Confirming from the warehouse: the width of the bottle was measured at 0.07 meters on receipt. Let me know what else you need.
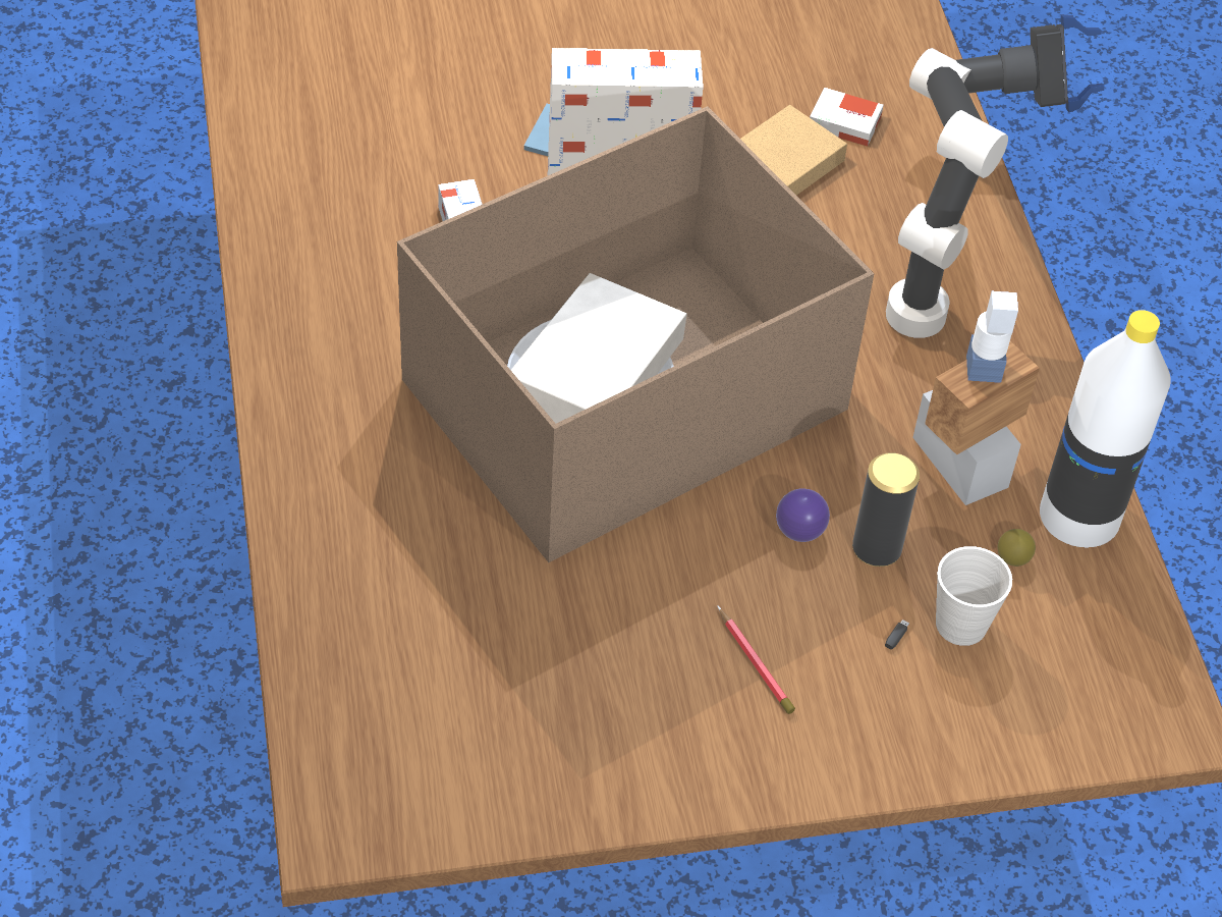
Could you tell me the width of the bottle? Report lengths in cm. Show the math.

Actual size ~ 7.0 cm, as given
Answer: 7.0 cm
